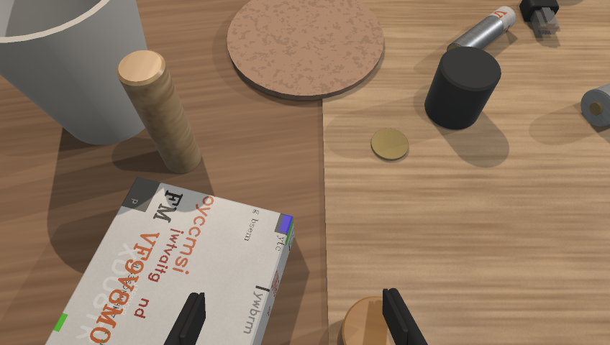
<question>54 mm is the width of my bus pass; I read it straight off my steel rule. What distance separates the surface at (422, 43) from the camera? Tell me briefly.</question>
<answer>Depth: 269 mm.</answer>
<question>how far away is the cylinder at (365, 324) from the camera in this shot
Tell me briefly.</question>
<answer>155 mm, roughly.</answer>
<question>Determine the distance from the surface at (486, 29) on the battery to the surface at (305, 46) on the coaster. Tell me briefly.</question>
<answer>It comes to 109 mm.</answer>
